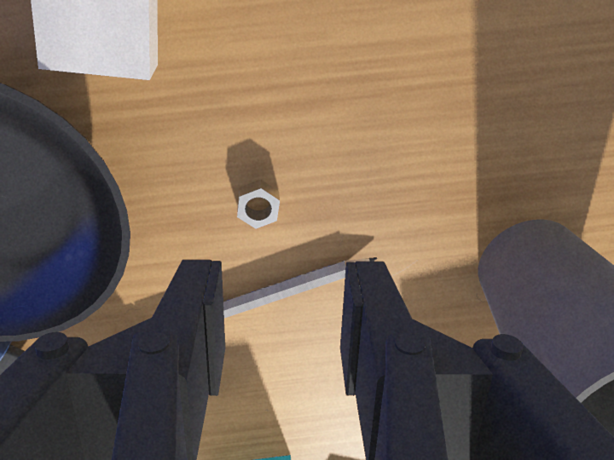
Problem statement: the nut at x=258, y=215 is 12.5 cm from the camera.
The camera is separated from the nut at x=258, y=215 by 12.5 cm.
